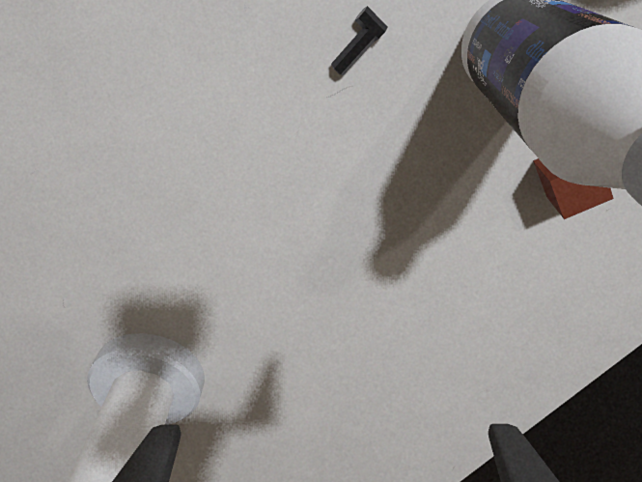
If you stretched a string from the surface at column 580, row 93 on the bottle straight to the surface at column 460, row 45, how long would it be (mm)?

133

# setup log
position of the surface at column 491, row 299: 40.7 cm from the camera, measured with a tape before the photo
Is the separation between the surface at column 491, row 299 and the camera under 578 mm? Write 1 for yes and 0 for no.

1

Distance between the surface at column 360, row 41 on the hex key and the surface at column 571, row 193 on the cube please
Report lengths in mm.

162

